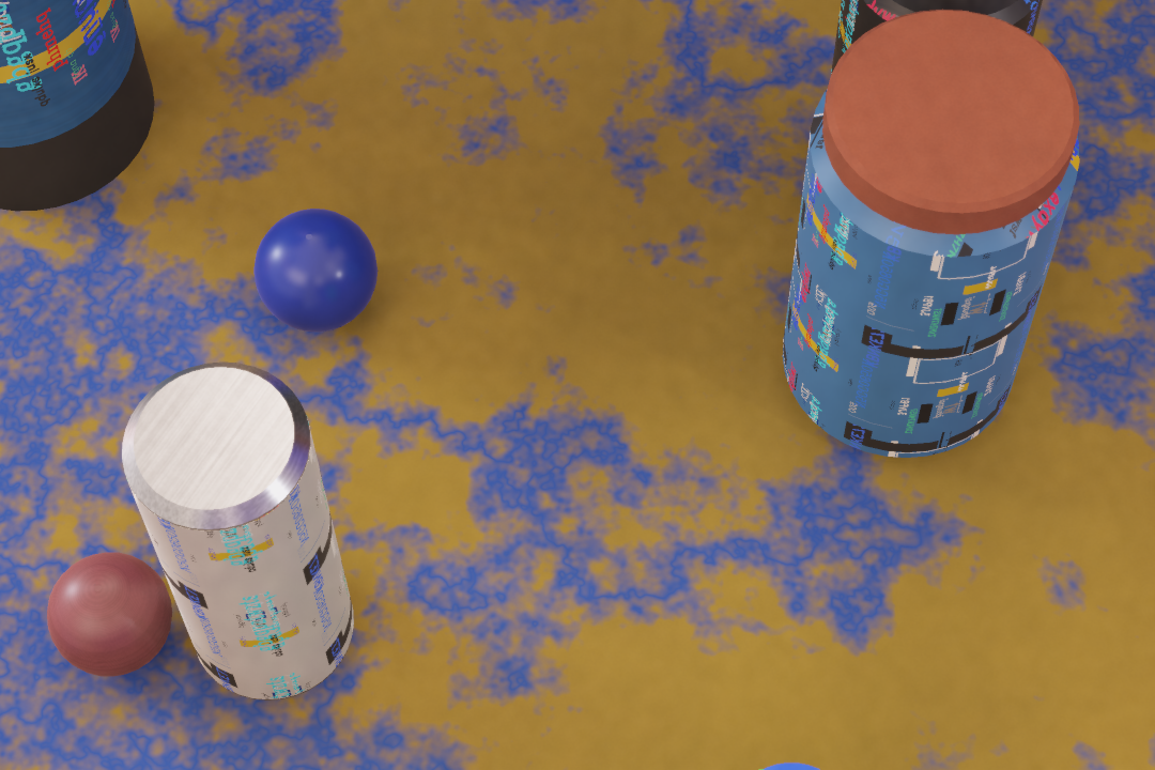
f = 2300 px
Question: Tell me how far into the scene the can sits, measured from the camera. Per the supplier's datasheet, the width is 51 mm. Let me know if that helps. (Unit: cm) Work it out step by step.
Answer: Actual size = 5.1 cm (given)
Edge pixels: (161, 564), (325, 498)
Size in the image = √((325 - 161)² + (564 - 498)²) = 177 px
Depth = focal length · actual size / size in the image = 2300 · 5.1 / 177 = 66.3 cm
